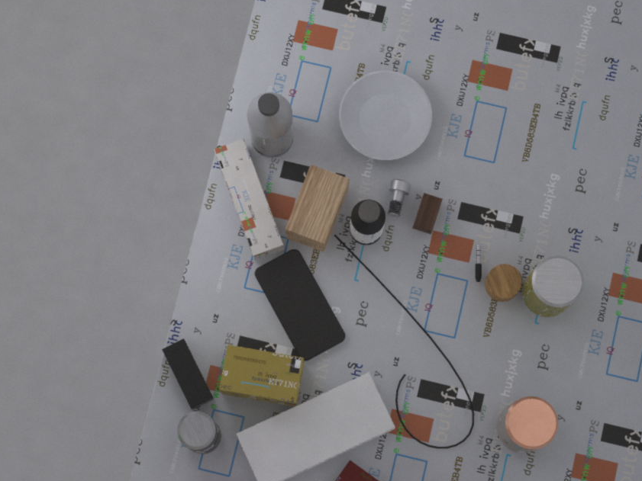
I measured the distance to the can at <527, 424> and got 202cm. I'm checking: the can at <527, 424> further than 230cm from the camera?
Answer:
No.
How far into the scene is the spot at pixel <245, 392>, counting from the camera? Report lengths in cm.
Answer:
206cm.
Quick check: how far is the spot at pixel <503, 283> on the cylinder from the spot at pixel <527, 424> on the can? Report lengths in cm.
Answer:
22cm.
